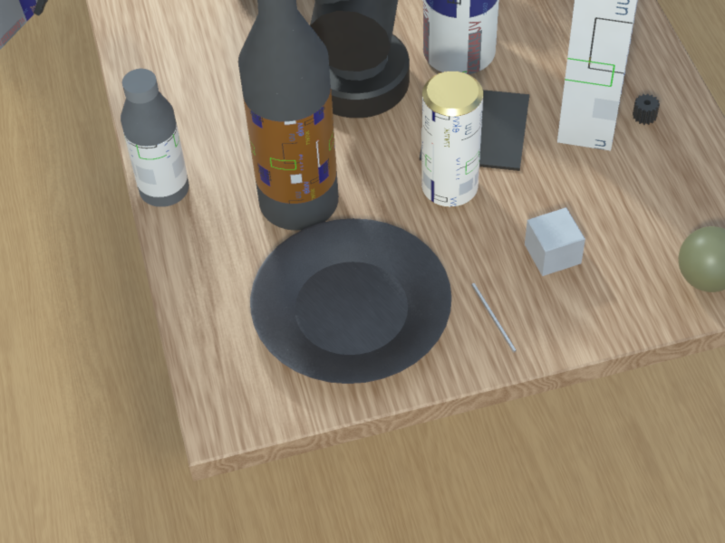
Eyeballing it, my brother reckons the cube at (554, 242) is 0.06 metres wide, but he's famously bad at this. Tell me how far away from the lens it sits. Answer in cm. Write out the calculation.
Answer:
True size ≈ 5.3 cm
Endpoints: (527, 250), (581, 232)
Size in pixels = √((581 - 527)² + (250 - 232)²) = 57 px
Focal length ≈ 1380 px
Distance = focal length × true size / size in pixels = 1380 × 5.3 / 57 = 128.3 cm
